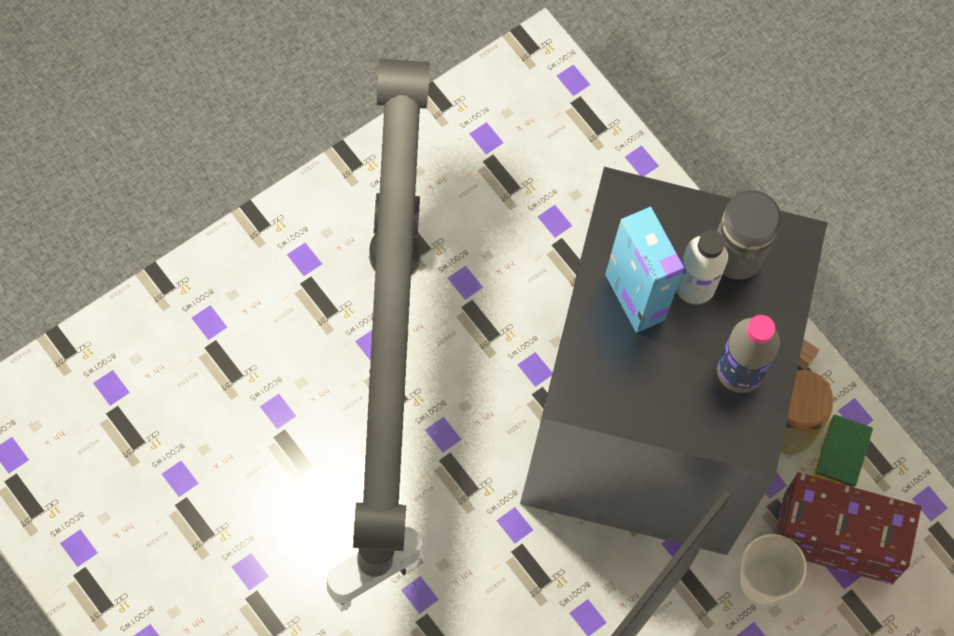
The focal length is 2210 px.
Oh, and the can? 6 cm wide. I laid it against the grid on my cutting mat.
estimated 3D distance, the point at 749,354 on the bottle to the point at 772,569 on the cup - 46 cm
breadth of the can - 6 cm
